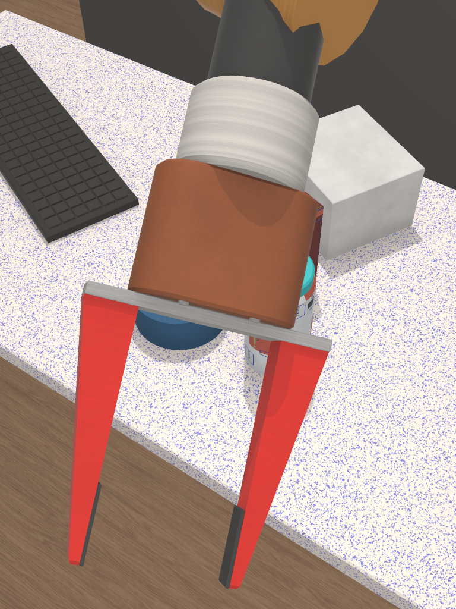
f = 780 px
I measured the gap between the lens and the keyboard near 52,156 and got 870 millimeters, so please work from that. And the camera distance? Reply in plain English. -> The depth of the keyboard near 52,156 is 870 millimeters.
